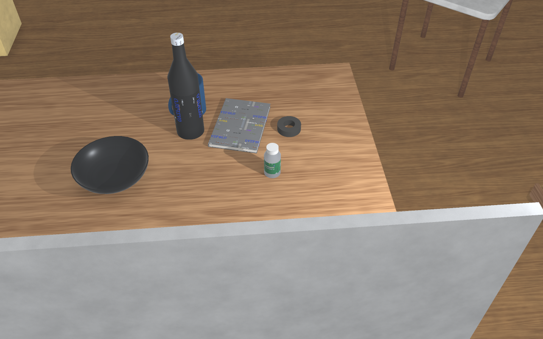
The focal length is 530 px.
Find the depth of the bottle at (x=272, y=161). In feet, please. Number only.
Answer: 4.3
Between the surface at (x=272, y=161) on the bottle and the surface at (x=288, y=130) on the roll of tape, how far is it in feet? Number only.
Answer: 0.6
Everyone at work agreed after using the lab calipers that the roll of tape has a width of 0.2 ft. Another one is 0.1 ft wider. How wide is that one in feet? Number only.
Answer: 0.3
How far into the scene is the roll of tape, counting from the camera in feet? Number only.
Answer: 4.4
